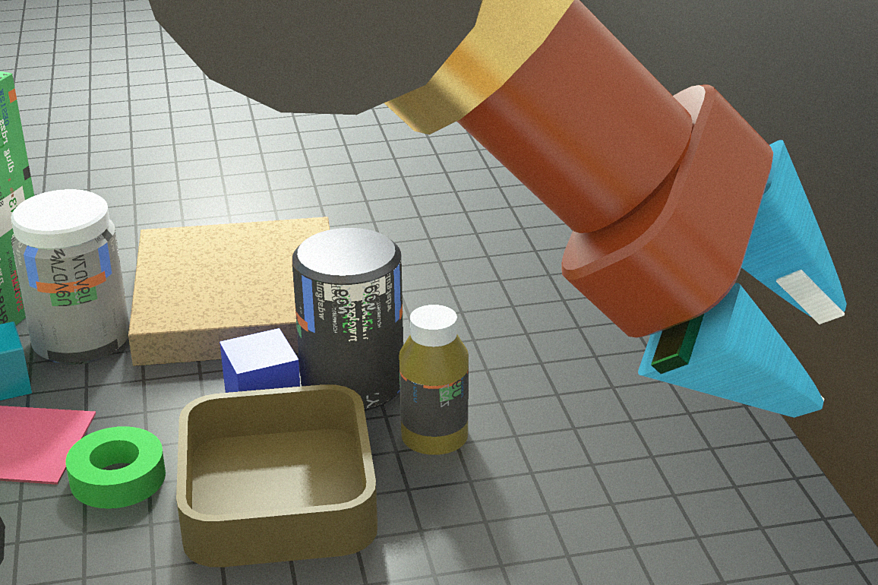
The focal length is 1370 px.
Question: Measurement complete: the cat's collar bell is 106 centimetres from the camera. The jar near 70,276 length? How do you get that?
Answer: Depth: about 99.9 cm
Edges: (55, 191), (84, 363)
Apparent span = sqrt((84 - 55)^2 + (363 - 191)^2) = 174 px
Actual span = depth * apparent span / focal length = 99.9 * 174 / 1370 = 12.7 cm
